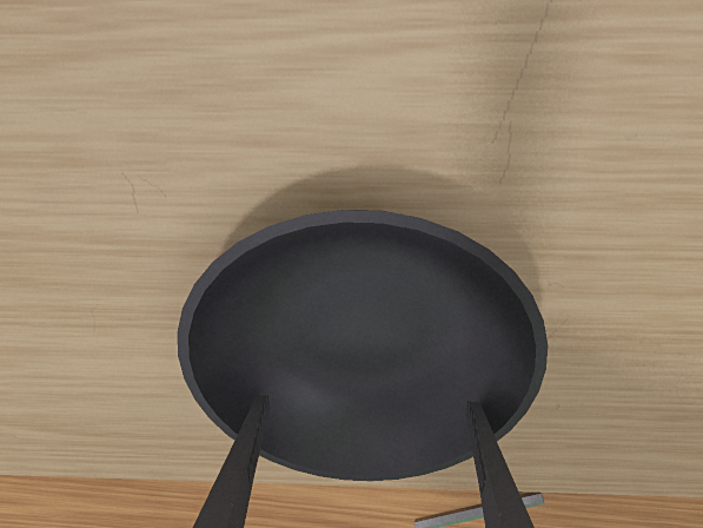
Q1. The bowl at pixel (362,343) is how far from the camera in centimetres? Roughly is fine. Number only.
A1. 15

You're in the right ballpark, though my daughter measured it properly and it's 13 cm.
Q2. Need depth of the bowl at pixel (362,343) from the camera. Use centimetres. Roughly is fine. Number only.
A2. 13

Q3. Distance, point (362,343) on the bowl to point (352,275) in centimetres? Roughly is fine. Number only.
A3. 2

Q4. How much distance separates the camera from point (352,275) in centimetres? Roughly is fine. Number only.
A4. 12

